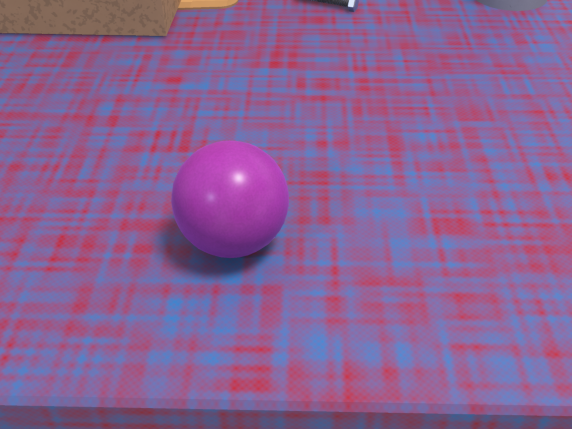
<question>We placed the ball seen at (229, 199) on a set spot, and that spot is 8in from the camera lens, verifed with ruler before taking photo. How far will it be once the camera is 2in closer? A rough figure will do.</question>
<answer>6in.</answer>
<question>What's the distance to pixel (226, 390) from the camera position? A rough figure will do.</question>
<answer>7in.</answer>
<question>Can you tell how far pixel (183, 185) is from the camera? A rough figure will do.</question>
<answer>8in.</answer>
